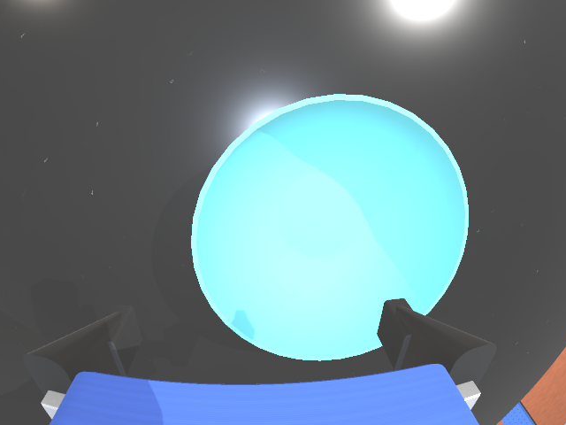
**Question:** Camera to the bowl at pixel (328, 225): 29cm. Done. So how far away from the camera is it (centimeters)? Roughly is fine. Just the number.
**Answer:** 29

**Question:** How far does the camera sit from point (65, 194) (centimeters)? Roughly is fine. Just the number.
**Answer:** 27

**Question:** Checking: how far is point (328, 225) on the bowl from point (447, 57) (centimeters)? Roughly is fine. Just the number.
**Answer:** 21

